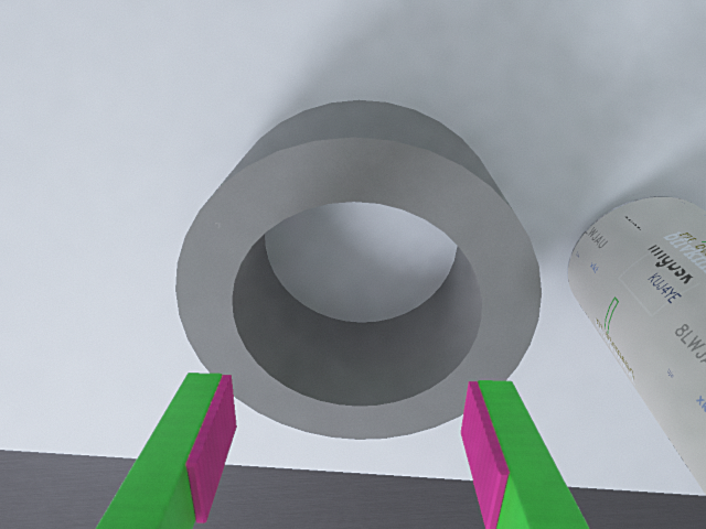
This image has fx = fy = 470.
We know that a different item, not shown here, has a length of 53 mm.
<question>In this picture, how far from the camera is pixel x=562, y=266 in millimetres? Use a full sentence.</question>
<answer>Seen from the camera, pixel x=562, y=266 lies at a depth of 185 mm.</answer>
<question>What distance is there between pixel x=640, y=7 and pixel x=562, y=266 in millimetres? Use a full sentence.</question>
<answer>From pixel x=640, y=7 to pixel x=562, y=266 it is 90 mm.</answer>
